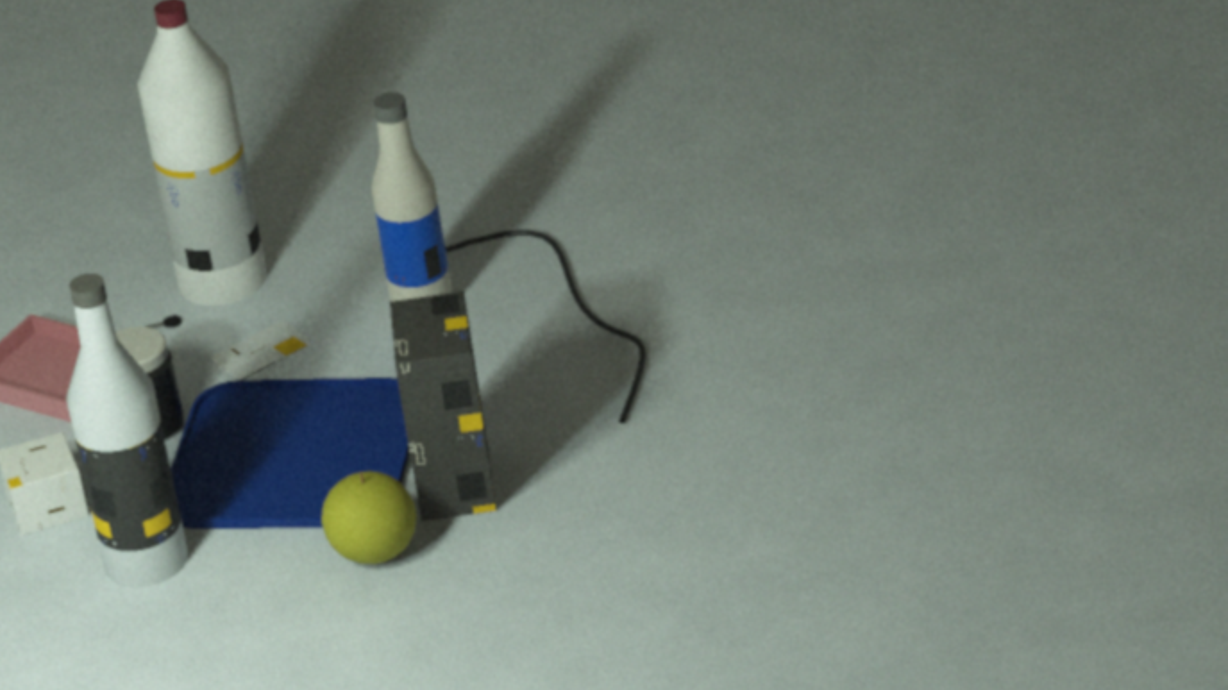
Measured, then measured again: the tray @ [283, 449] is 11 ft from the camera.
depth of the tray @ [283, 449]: 11 ft.
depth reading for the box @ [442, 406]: 10 ft.
